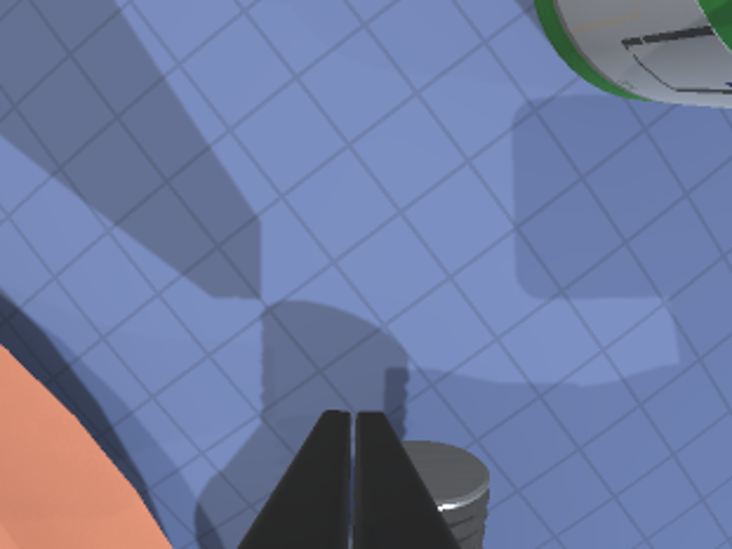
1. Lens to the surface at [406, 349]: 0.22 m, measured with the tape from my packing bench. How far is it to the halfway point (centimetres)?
Going by the figure you gave, it's 11 centimeters.
